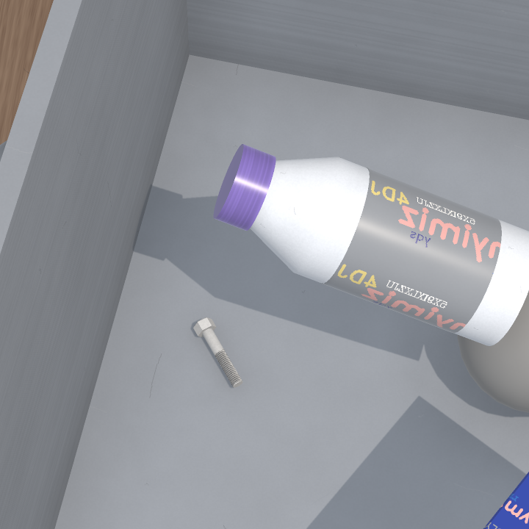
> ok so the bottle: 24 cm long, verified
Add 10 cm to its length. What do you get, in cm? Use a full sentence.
That would be 34 cm.
